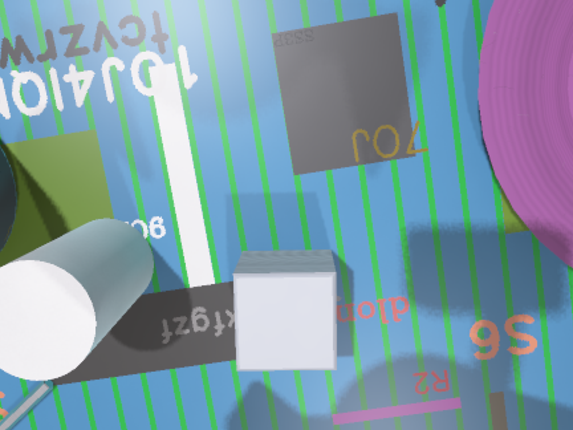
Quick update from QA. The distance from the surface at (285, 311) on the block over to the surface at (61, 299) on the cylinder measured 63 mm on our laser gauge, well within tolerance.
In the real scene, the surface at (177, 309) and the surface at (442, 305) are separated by 94 mm, point to point.
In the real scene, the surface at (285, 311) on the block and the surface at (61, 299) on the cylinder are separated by 63 mm, point to point.
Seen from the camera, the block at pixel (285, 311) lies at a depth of 172 mm.
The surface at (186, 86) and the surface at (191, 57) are 10 mm apart.
